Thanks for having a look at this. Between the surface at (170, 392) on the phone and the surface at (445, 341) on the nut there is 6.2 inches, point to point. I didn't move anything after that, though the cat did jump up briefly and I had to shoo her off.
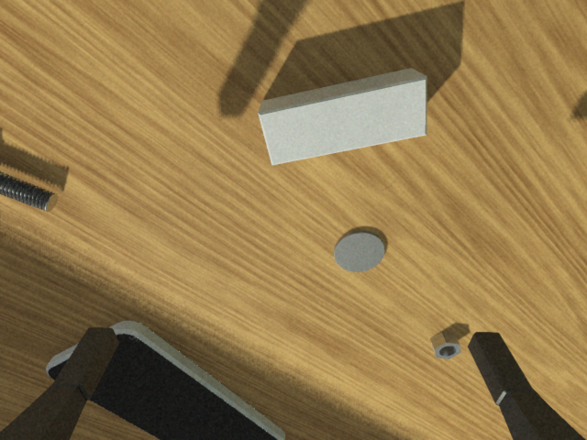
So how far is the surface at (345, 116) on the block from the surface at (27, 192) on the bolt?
4.6 inches
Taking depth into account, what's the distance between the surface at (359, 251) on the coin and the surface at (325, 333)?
2.3 inches
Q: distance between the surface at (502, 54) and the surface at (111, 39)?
4.8 inches
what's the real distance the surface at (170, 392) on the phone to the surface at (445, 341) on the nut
6.2 inches
